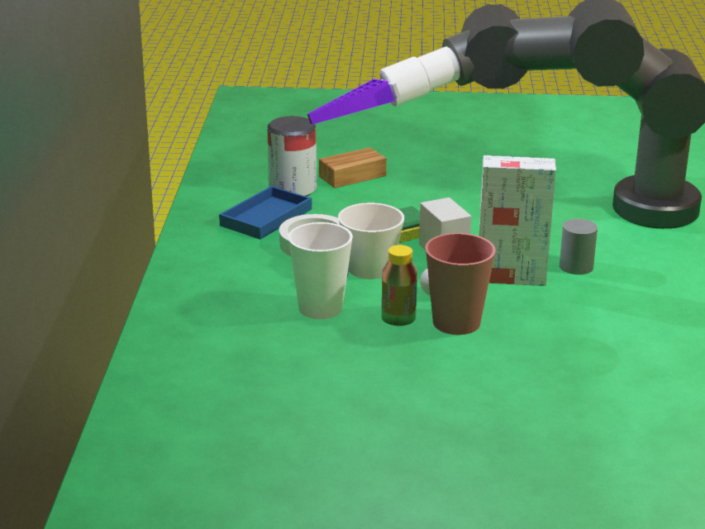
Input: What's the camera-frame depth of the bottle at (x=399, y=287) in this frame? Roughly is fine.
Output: 172 cm.
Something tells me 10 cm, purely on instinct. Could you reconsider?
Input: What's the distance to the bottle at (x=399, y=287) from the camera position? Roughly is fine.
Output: 172 cm.
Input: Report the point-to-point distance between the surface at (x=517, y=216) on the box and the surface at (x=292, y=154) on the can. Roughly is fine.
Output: 41 cm.
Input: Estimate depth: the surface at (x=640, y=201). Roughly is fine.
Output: 200 cm.
